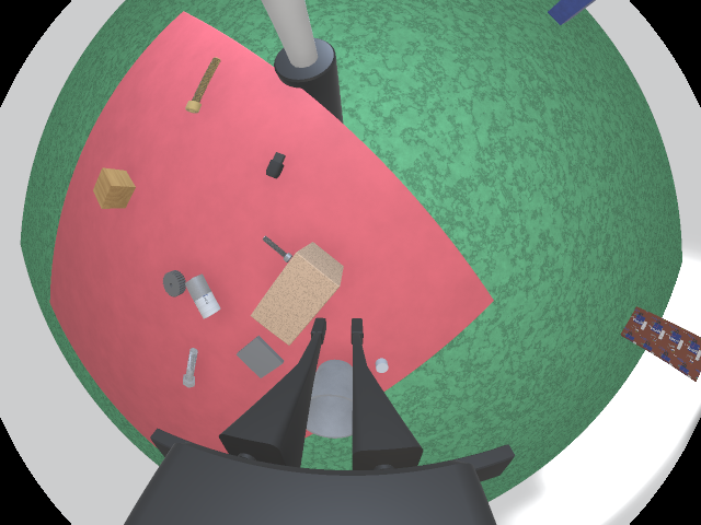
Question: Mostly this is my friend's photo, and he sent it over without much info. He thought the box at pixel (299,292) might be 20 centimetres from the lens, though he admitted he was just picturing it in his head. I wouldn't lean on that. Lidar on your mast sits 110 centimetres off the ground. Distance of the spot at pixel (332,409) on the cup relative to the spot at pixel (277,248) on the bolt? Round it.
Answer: roughly 25 centimetres

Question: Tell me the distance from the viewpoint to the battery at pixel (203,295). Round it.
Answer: roughly 30 centimetres

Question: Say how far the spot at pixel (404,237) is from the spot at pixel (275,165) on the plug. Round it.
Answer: roughly 19 centimetres

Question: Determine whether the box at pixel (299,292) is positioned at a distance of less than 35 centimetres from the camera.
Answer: yes

